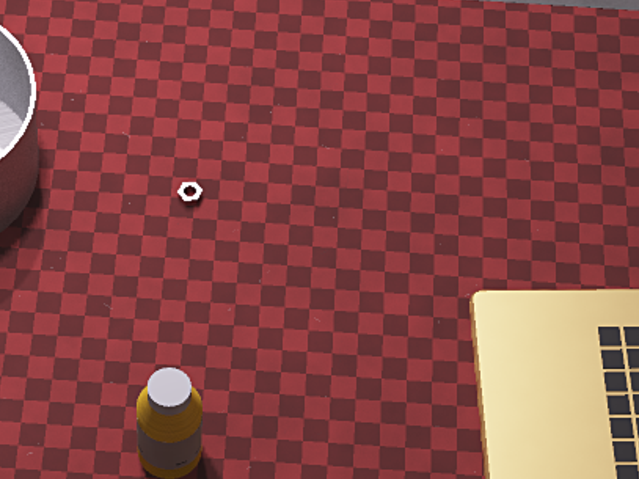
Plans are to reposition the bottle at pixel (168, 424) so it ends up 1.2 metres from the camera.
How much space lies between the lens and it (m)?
1.51 metres, roughly.
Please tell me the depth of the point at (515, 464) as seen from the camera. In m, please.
Looks like 1.58 metres.
